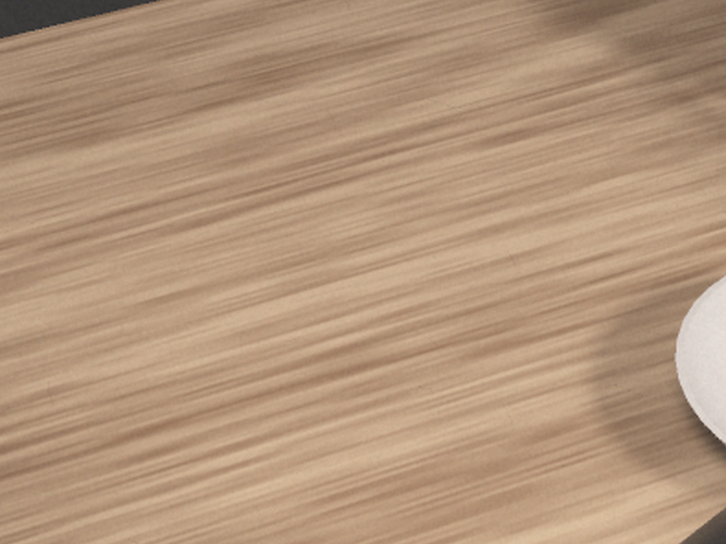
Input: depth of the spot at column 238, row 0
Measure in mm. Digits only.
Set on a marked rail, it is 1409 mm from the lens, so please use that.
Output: 1409
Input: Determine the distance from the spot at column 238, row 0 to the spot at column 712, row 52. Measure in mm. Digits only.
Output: 315
